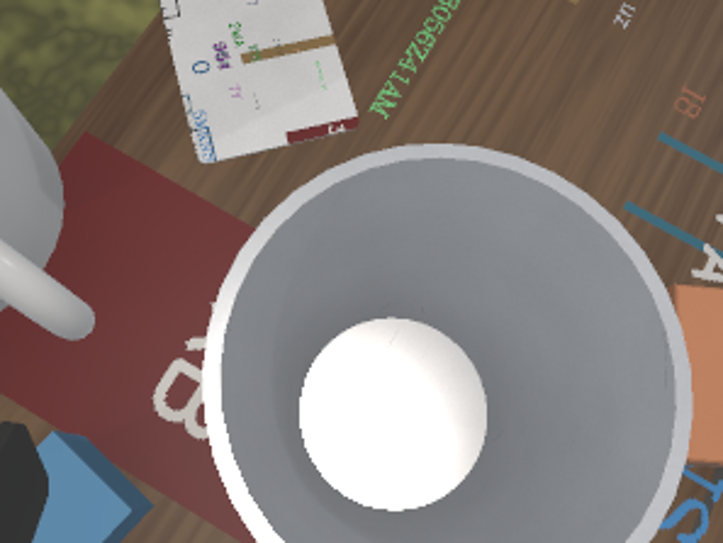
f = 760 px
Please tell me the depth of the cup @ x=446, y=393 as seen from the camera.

226 millimetres

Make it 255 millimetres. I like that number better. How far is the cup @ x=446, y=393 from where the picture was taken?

226 millimetres

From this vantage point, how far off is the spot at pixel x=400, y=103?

253 millimetres

